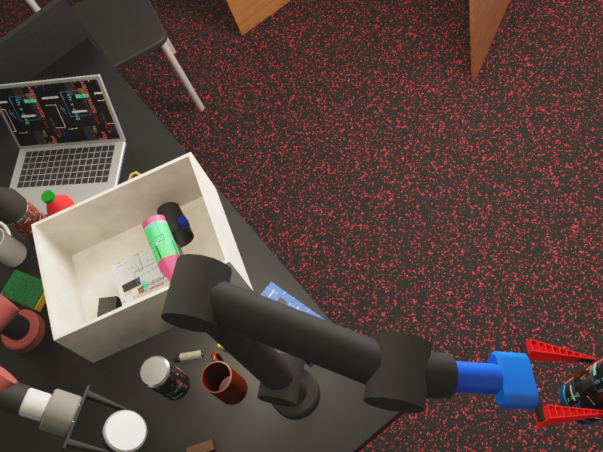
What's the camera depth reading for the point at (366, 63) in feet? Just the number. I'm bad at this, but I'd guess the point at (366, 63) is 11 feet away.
9.8
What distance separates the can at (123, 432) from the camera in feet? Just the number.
4.5
